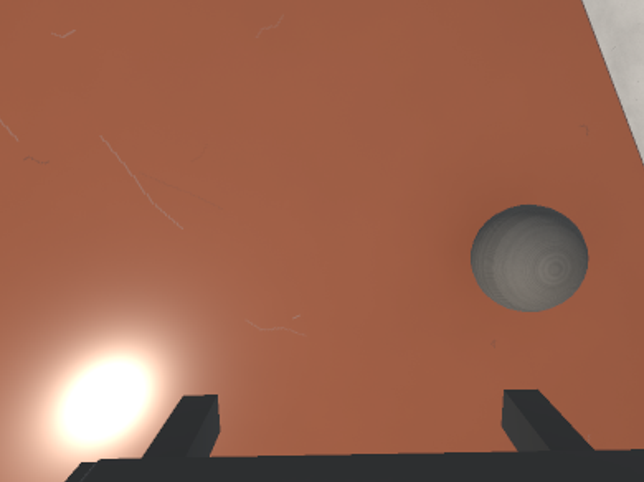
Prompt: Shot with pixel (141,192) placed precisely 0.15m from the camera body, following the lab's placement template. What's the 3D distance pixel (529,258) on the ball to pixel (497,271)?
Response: I get 0.01m.

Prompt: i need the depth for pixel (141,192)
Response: 0.15m from the camera.

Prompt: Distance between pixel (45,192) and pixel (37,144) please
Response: 0.016m

